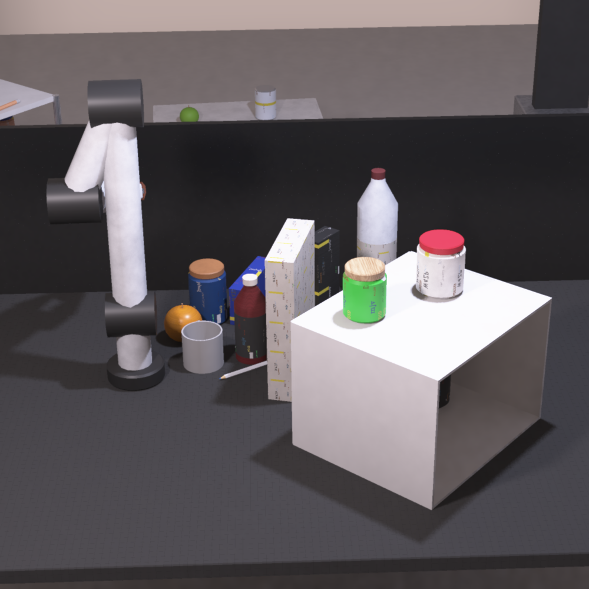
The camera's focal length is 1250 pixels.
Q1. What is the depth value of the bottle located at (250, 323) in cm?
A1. 253 centimeters.

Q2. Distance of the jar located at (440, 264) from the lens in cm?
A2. 223 centimeters.

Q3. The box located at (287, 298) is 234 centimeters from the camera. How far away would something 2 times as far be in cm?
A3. 468 centimeters.

